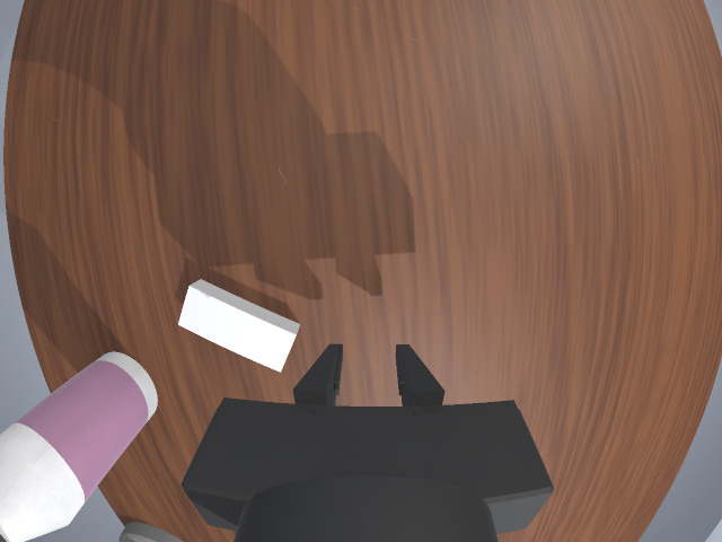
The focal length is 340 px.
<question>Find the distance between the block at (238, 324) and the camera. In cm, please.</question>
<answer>17.2 cm.</answer>
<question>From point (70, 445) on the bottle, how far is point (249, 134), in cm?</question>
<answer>18.7 cm.</answer>
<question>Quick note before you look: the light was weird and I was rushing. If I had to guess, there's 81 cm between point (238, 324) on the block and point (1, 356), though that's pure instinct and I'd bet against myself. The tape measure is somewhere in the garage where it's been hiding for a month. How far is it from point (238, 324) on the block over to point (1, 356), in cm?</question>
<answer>166.8 cm.</answer>
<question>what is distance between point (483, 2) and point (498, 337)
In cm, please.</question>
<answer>21.1 cm.</answer>
